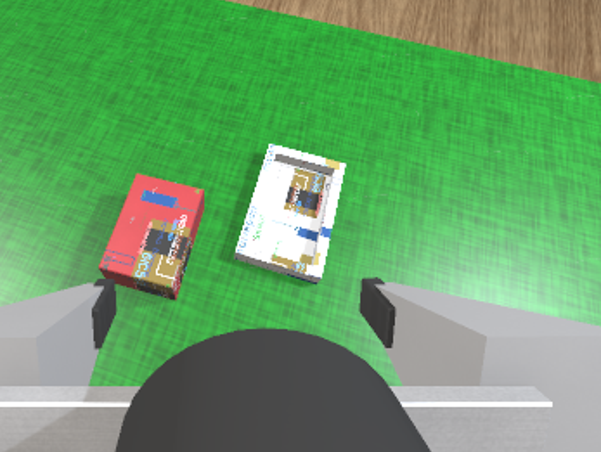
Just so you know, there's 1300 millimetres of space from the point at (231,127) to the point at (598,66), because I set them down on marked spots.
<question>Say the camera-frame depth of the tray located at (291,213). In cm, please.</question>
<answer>30.8</answer>
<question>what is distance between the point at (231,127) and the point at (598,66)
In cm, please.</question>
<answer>130</answer>
